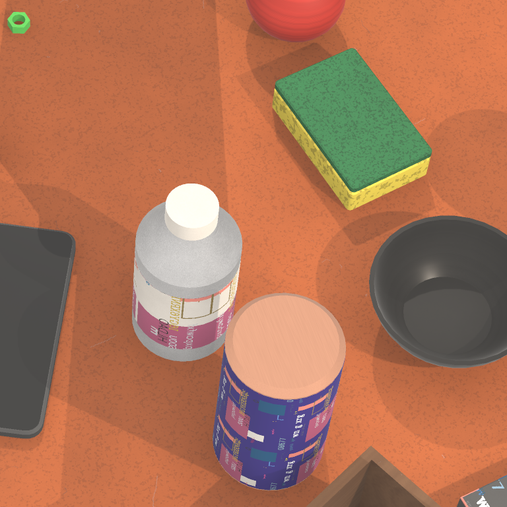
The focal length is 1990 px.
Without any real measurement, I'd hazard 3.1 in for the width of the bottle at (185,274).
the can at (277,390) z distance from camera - 41.8 in
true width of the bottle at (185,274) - 2.4 in
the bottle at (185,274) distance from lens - 44.4 in
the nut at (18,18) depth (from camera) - 52.1 in
